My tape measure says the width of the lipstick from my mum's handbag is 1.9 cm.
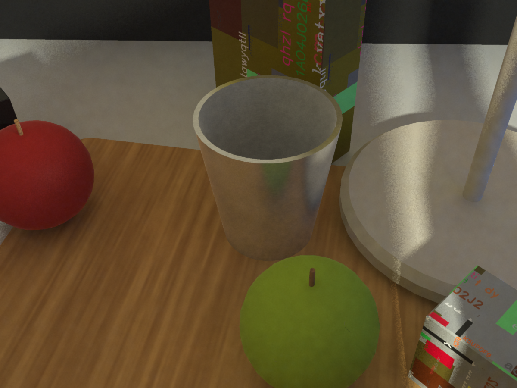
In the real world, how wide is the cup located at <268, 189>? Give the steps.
Distance ≈ 31.1 cm
Edge pixels: (200, 148), (326, 182)
Apparent size = sqrt((326 - 200)^2 + (182 - 148)^2) = 131 px
Focal length ≈ 580 px
Real size = distance * apparent size / focal length = 31.1 * 131 / 580 = 7.0 cm
